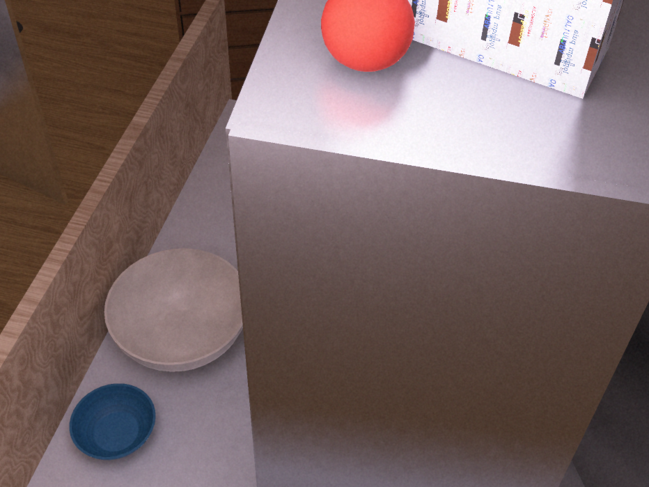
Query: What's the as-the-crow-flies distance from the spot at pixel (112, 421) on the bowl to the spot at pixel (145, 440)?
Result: About 69 millimeters.
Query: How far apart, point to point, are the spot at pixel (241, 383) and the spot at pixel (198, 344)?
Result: About 82 millimeters.
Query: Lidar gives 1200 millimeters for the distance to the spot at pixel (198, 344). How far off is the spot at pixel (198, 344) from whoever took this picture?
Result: 1200 millimeters.
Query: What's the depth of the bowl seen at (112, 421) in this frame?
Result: About 1128 millimeters.
